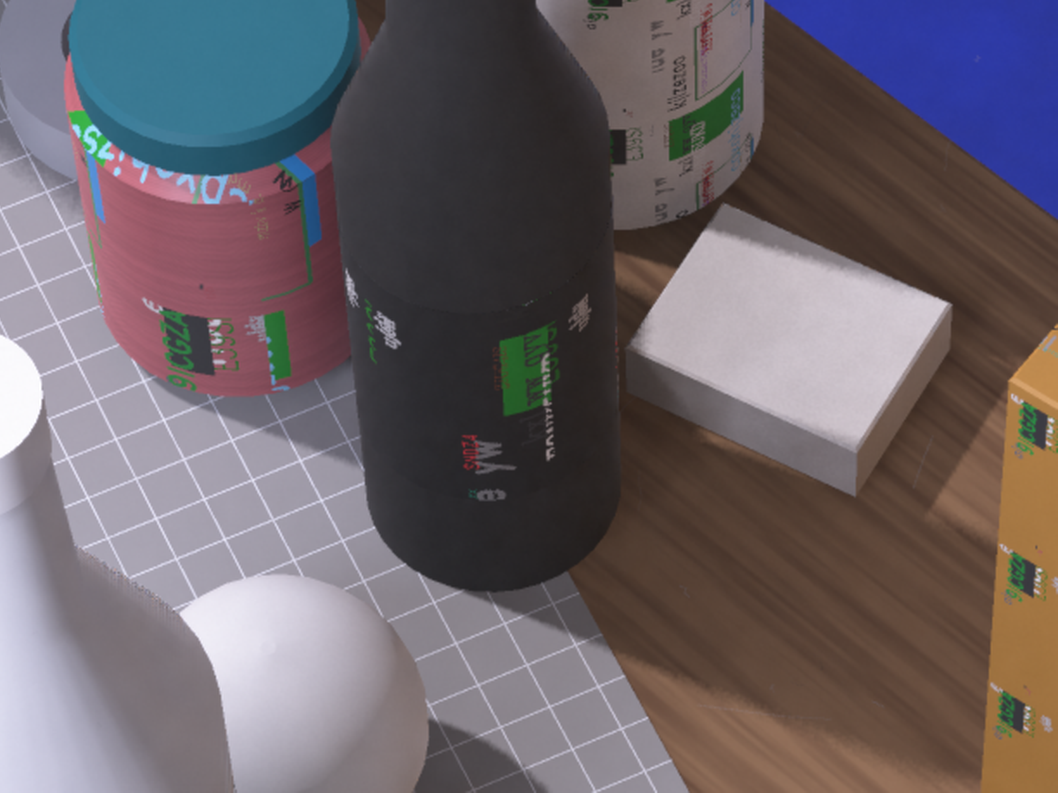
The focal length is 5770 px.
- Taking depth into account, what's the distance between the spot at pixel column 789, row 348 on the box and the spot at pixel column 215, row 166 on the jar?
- 0.15 m
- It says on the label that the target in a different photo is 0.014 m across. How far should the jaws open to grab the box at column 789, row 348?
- 0.06 m
